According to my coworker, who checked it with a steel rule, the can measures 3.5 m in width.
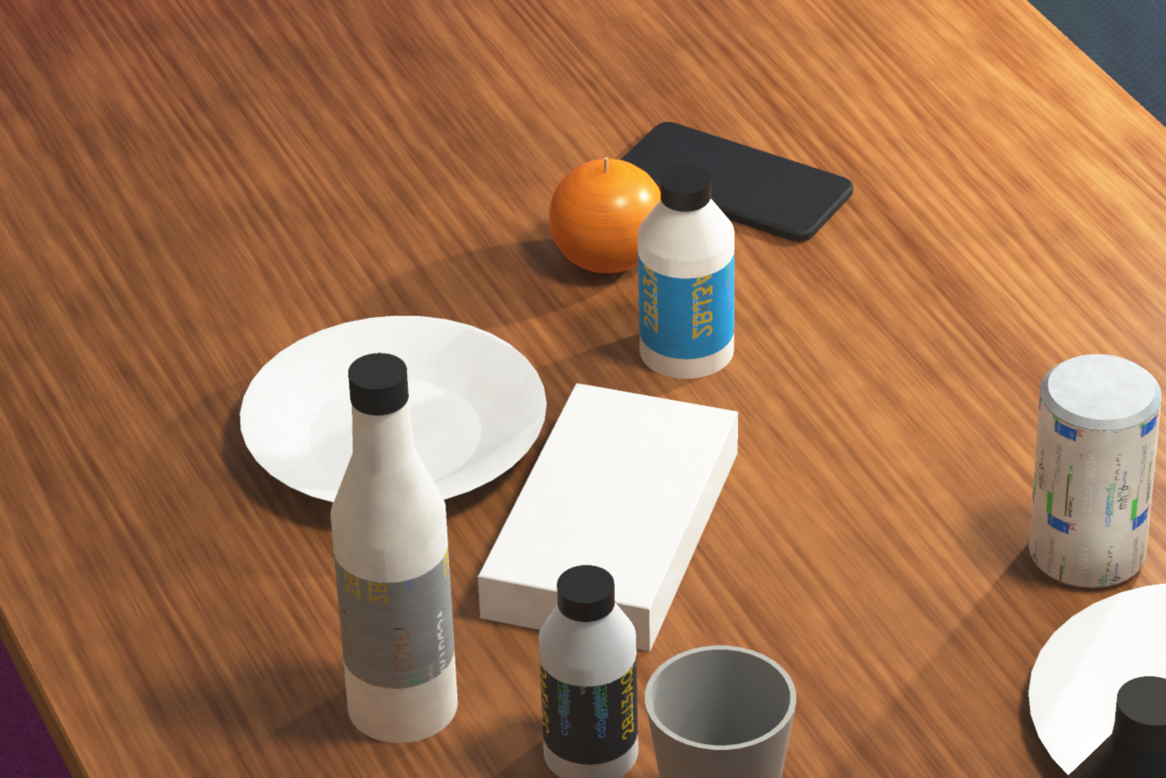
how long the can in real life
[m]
0.13 m
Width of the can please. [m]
That 3.5 m doesn't fit this picture. I'd estimate 0.06 m.
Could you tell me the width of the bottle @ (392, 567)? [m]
0.06 m
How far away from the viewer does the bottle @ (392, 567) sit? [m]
1.84 m
